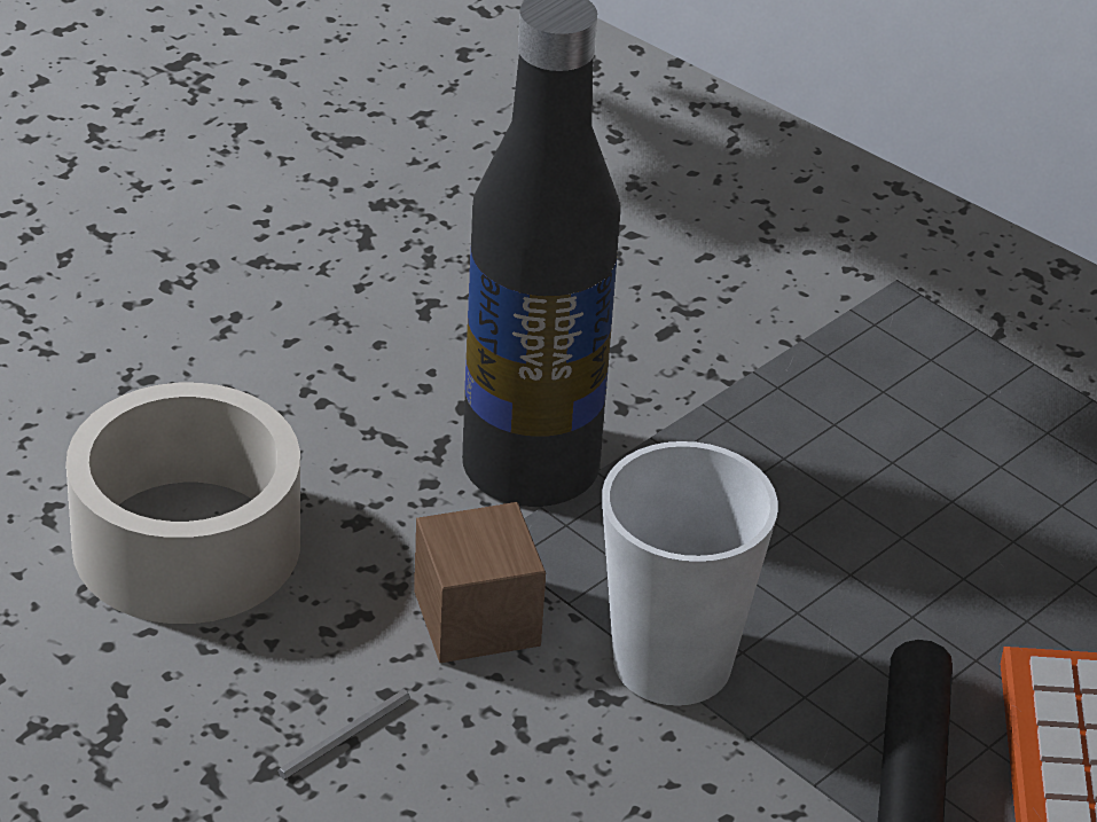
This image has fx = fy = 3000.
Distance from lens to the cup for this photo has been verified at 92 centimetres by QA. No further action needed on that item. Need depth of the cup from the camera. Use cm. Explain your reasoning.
Distance from the camera = 92.0 cm, as given
So the depth is 92.0 cm.
